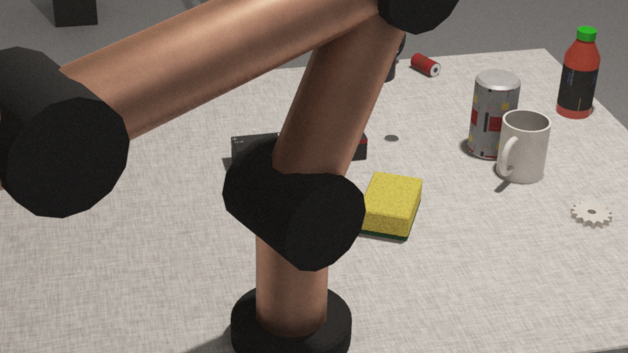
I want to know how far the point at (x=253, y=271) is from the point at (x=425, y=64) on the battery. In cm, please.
63.6cm

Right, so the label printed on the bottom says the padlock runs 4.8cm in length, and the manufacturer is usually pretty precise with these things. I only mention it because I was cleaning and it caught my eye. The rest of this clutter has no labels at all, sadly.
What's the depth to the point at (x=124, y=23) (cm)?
363.6cm

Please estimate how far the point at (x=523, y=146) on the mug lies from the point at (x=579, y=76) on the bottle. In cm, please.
23.5cm

